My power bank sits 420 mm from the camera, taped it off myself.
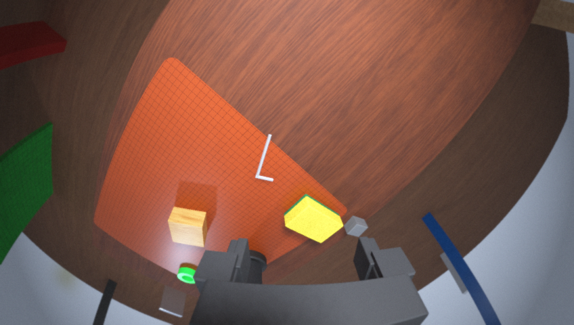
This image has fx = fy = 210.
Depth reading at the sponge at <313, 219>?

348 mm.

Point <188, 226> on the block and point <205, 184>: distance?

83 mm.

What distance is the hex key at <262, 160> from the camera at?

313 mm.

